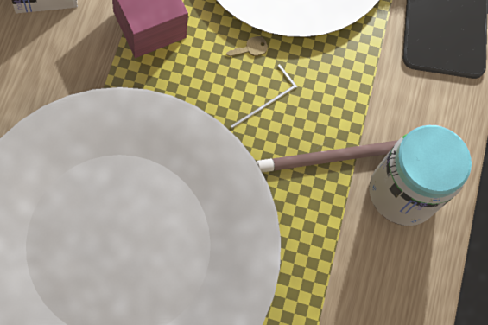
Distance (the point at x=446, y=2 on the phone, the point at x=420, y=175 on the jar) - 0.227 m.
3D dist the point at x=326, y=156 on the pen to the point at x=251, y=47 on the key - 0.122 m.
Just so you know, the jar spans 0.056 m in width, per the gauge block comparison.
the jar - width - 0.056 m.
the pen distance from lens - 0.751 m.
